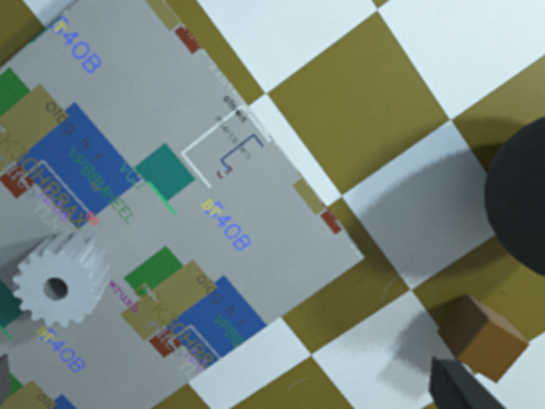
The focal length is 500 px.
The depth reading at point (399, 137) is 0.222 meters.
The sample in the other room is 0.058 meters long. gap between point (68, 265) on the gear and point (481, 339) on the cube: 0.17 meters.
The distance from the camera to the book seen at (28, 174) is 0.197 meters.
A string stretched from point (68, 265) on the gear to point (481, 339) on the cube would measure 0.17 meters.
